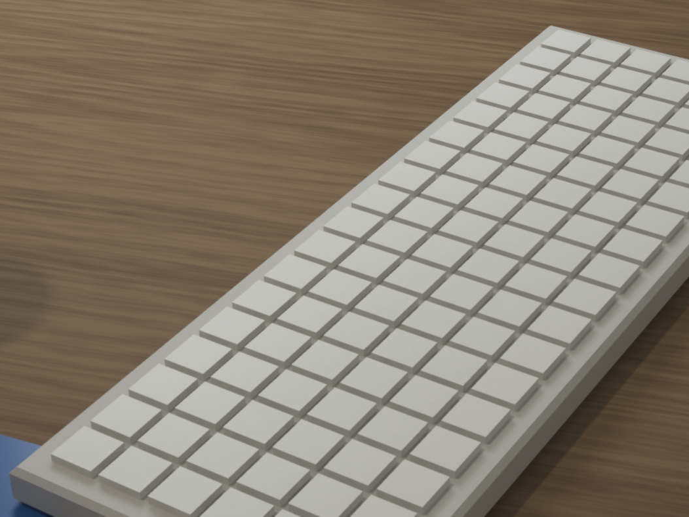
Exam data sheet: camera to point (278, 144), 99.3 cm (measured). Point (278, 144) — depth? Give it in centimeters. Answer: 99.3
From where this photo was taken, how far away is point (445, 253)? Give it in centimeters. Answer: 85
